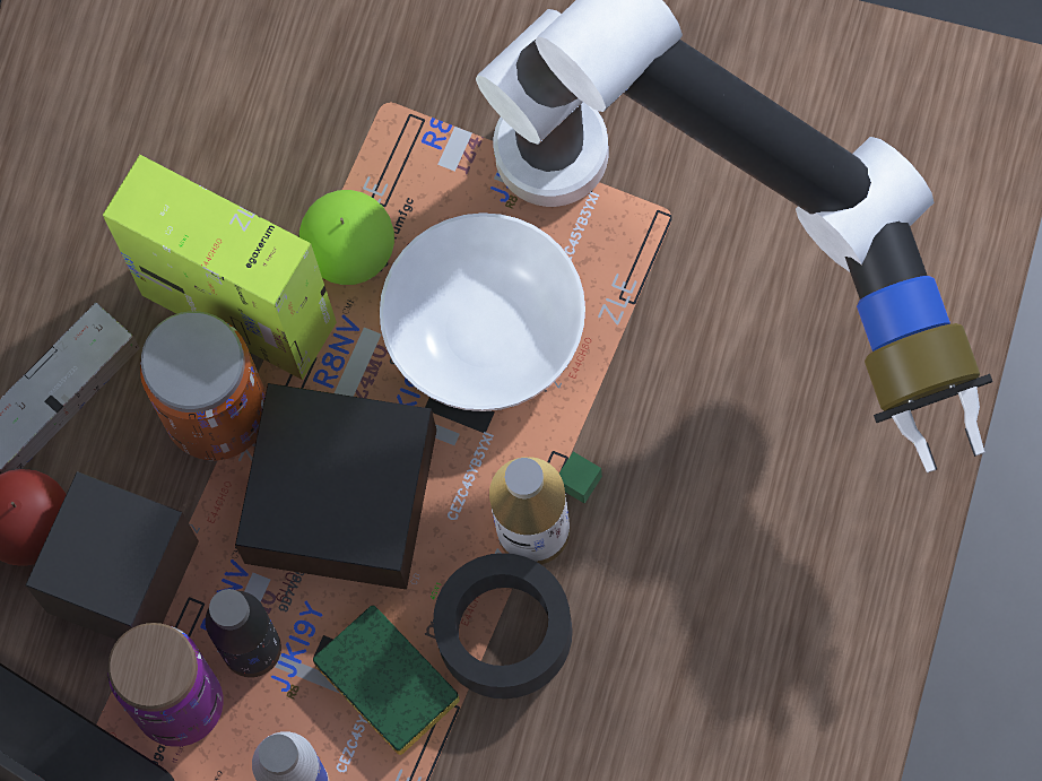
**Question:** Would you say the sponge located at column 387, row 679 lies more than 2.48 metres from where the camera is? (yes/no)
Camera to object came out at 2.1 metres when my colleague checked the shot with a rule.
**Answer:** No.

